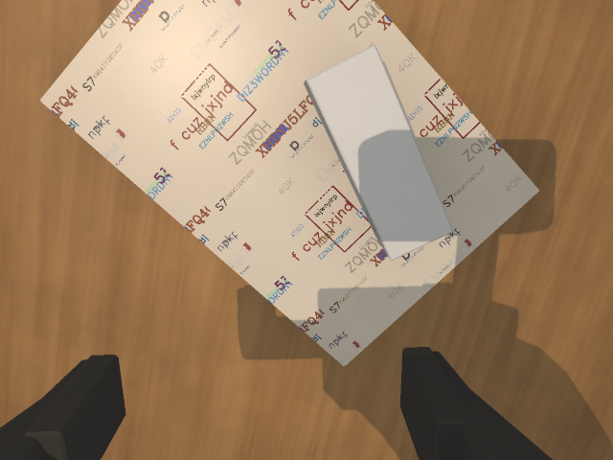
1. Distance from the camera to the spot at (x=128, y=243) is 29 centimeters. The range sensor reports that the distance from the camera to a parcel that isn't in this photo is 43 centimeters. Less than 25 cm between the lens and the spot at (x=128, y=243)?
no
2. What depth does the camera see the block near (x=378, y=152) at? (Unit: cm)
It's 22.7 cm away.
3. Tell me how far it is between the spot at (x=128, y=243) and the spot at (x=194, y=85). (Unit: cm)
It comes to 10.9 cm.
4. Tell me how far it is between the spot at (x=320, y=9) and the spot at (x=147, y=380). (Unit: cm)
I get 26.4 cm.
